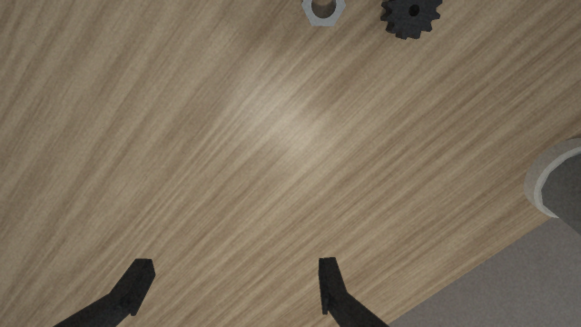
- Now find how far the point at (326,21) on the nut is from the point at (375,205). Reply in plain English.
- In the real scene, the point at (326,21) on the nut and the point at (375,205) are separated by 0.209m, point to point.
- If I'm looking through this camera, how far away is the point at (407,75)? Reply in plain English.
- Measured from the camera, the point at (407,75) is 0.306m away.
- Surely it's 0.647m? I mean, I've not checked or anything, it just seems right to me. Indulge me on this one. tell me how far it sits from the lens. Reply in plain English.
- The point at (407,75) has a depth from the camera of 0.306m.
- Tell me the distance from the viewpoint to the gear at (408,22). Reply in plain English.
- The distance between the lens and the gear at (408,22) is 0.267m.
